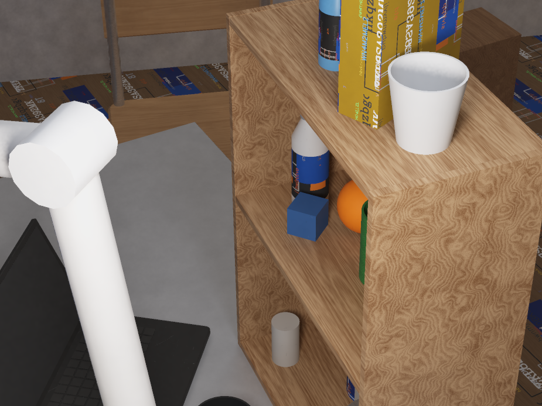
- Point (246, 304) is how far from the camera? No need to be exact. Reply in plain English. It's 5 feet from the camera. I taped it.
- 5 feet, as you mentioned.
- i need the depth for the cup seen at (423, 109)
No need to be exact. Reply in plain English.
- That's 3 feet.
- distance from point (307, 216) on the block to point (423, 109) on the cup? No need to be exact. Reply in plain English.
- Straight line: 1 foot.
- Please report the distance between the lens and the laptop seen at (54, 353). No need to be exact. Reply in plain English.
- It's 5 feet away.
